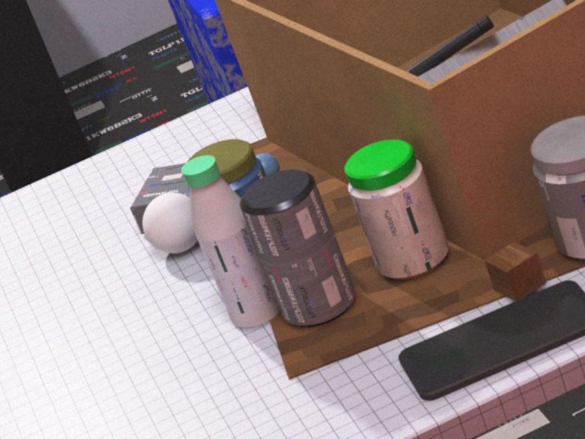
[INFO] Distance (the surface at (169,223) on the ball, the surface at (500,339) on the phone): 1.3 feet
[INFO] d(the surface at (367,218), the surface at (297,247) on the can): 0.2 feet
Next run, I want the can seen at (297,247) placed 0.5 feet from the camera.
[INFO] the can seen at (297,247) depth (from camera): 5.6 feet
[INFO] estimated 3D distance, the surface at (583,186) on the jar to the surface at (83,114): 9.6 feet
